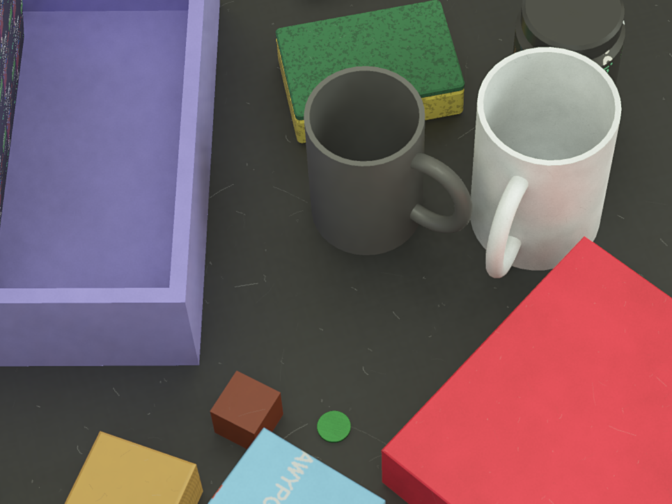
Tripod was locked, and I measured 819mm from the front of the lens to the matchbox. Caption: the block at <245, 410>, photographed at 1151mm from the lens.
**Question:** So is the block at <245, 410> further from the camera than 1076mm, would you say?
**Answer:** yes

